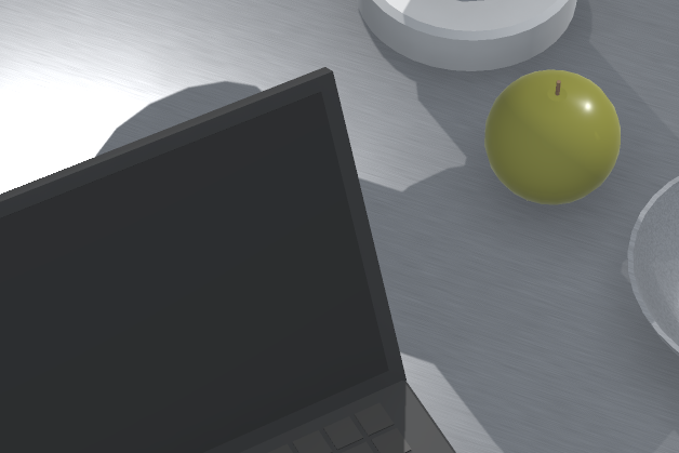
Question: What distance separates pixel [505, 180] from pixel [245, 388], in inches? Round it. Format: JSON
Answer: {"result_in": 9}

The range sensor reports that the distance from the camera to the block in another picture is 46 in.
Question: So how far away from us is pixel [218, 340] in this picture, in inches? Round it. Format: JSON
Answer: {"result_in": 47}

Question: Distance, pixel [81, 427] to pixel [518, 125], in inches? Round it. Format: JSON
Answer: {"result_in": 12}

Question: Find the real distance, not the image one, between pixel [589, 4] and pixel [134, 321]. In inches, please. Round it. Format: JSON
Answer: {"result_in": 17}

